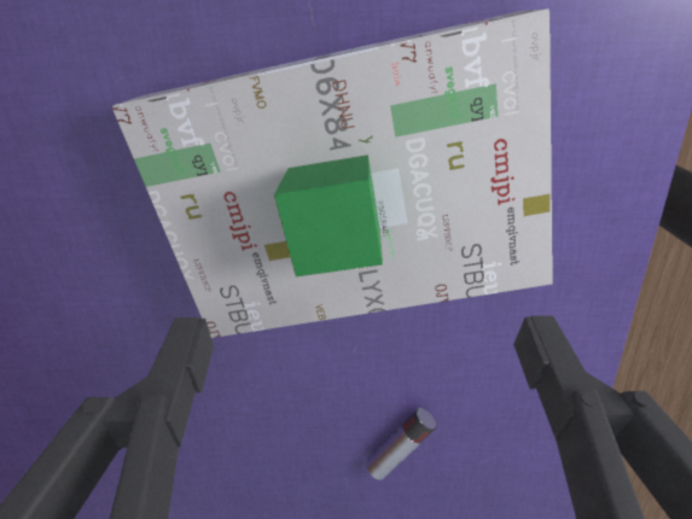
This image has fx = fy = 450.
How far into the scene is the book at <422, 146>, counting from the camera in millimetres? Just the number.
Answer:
211
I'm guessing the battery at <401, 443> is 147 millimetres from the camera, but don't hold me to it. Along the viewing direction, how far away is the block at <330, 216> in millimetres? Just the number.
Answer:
187
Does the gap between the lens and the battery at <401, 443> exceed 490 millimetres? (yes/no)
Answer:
No
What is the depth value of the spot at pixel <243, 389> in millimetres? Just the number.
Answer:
334
